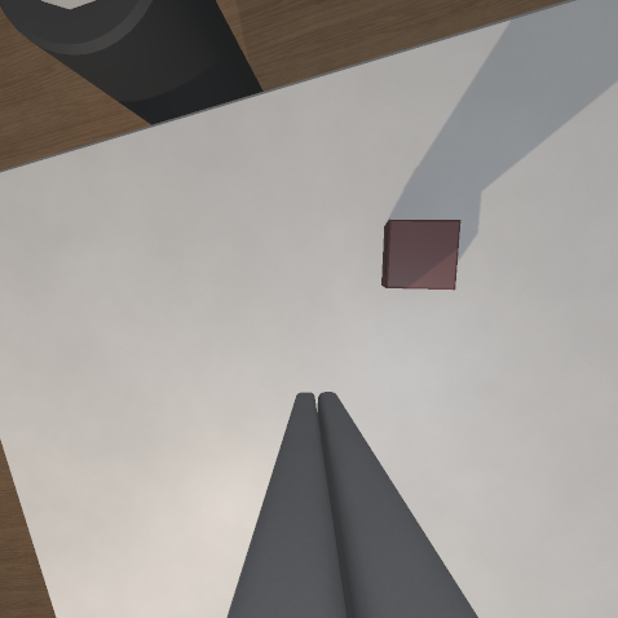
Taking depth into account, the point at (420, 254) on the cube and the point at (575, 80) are 10.4 centimetres apart.
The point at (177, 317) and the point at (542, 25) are 21.7 centimetres apart.
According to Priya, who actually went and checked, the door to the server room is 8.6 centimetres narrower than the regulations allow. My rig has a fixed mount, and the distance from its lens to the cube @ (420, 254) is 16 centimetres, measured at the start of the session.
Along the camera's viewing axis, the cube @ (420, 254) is 16 centimetres out.
